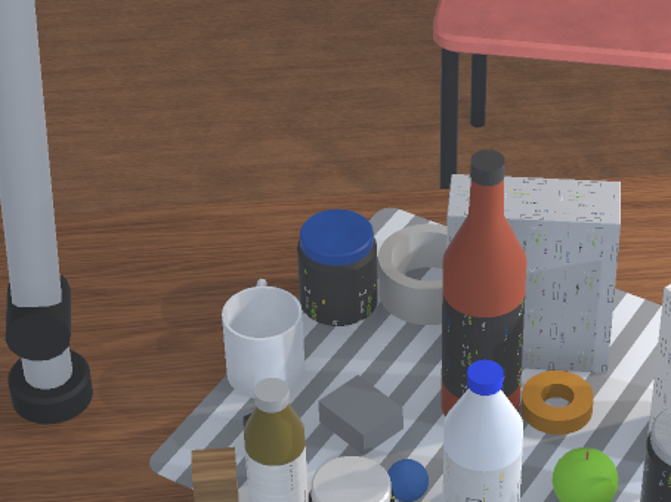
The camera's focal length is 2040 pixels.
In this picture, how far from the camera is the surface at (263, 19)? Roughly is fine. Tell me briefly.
Depth: 394 cm.
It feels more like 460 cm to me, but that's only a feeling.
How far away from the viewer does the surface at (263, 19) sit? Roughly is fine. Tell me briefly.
Approximately 394 cm.
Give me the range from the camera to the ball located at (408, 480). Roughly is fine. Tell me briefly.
185 cm.
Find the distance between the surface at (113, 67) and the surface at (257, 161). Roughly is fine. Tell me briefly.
Straight line: 41 cm.
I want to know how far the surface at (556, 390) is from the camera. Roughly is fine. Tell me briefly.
Approximately 197 cm.
